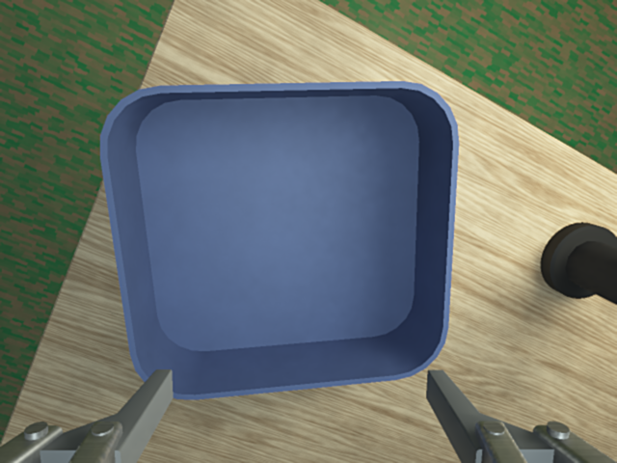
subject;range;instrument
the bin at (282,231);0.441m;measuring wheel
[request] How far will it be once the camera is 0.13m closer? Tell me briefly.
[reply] That comes to 0.311m.
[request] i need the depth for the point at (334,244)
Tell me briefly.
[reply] 0.451m.
